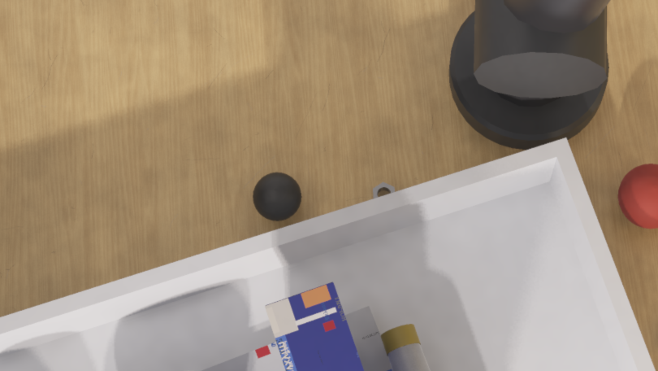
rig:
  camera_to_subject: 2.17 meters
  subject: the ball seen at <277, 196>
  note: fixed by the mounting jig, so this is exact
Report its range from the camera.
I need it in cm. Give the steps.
Depth = 217.0 cm (given)
So the depth is 217.0 cm.
